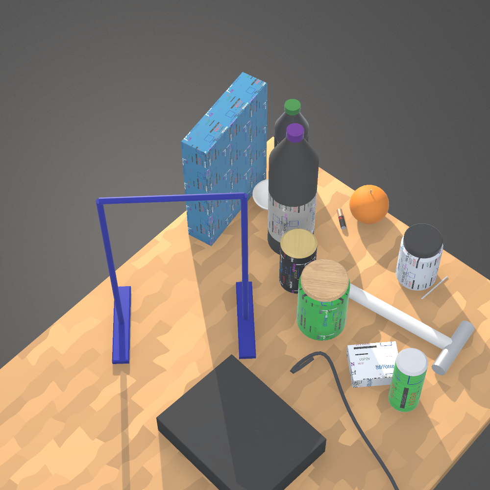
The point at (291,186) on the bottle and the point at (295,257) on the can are 0.13 m apart.
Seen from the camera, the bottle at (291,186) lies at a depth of 1.93 m.
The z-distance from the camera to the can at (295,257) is 1.95 m.
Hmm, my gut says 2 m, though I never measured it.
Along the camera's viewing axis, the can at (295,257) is 1.95 m out.
